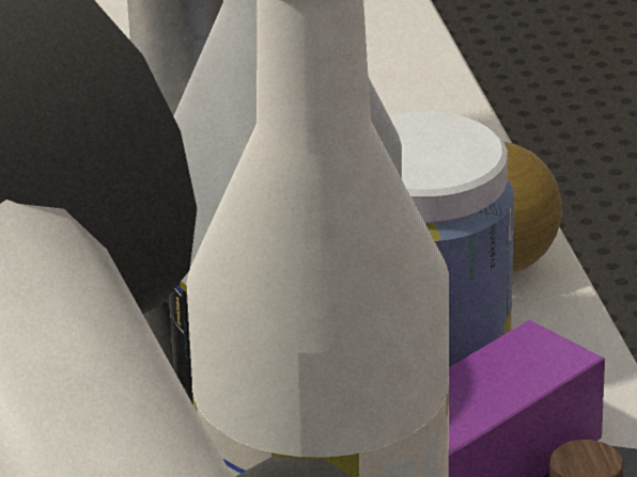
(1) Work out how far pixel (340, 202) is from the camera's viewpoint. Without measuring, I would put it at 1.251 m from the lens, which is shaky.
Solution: 0.717 m
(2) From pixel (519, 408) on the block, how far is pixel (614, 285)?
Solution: 1.825 m
